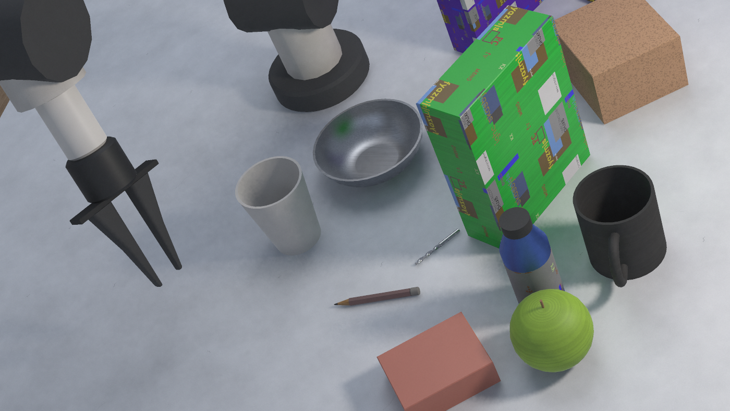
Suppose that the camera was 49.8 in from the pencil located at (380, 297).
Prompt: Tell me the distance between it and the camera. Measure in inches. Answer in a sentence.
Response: Measured from the camera, the pencil located at (380, 297) is 49.8 in away.

